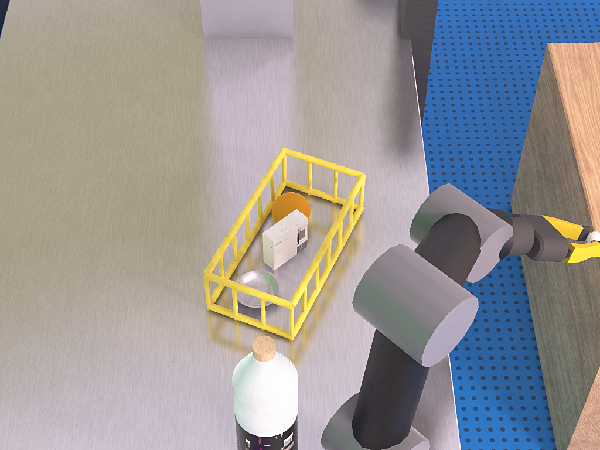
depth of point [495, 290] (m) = 2.84
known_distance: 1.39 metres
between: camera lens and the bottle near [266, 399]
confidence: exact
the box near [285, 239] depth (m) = 1.8
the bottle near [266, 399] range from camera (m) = 1.39
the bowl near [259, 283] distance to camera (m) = 1.81
